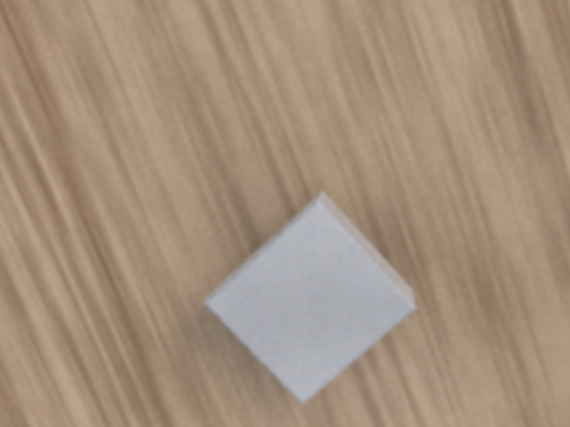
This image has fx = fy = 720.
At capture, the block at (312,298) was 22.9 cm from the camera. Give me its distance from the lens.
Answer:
22.9 cm
